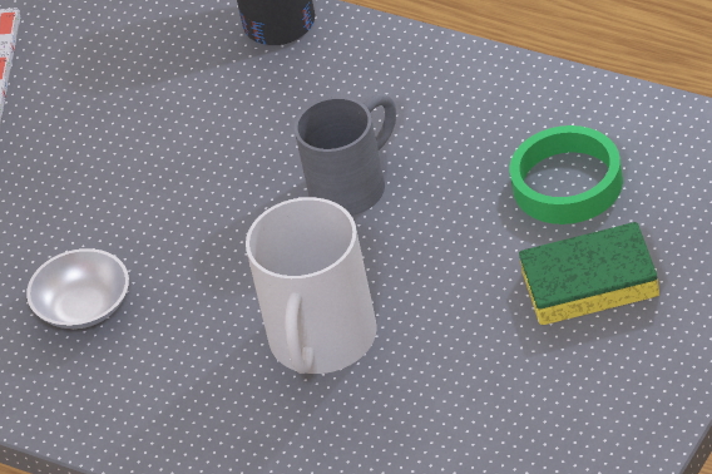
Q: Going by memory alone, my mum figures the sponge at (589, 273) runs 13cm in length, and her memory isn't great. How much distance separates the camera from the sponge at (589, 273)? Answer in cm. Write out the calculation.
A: Actual size ~ 10.2 cm
Edges: (527, 288), (649, 258)
Apparent size = sqrt((649 - 527)**2 + (288 - 258)**2) = 126 px
Focal length ~ 4030 px
Depth = focal length * actual size / apparent size = 4030 * 10.2 / 126 = 326.2 cm
